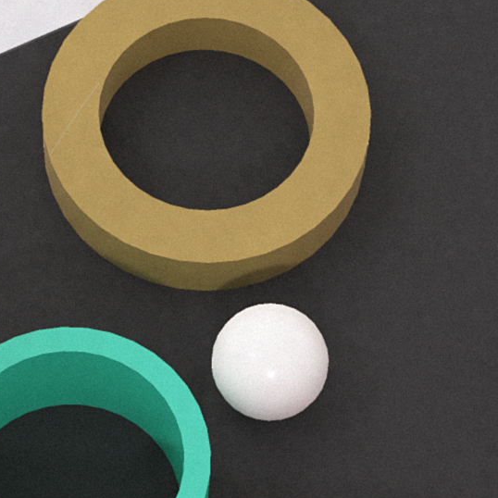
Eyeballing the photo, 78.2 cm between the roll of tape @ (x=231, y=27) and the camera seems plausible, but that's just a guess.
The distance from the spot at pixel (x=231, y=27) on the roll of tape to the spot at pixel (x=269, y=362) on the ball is 13.9 cm.
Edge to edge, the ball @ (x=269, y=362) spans 3.9 cm.
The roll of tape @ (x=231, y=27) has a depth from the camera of 111.9 cm.
